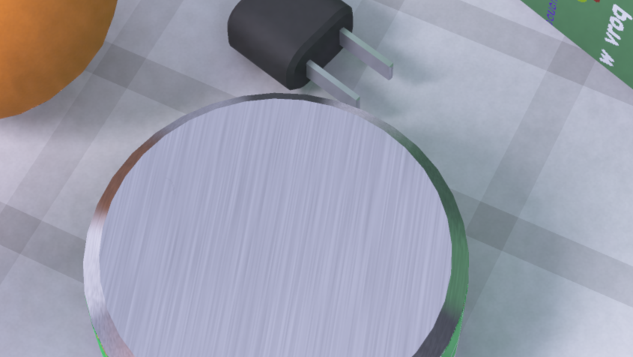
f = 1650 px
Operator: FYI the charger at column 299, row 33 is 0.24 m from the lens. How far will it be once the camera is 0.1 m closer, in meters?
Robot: 0.14 m.
